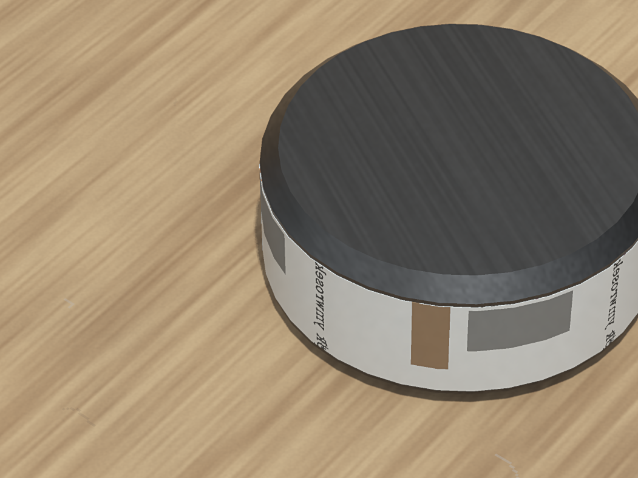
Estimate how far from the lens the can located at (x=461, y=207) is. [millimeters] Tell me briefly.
It's roughly 496 mm from the lens.

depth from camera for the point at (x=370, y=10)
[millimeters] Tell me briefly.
Depth: 595 mm.

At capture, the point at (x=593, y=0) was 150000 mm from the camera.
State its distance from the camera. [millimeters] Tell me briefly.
Roughly 596 mm. The 150000 mm figure must have the wrong number or unit.

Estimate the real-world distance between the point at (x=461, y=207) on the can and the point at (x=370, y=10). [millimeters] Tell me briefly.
Somewhere around 111 mm.

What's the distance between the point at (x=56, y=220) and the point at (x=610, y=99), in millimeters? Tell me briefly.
~126 mm

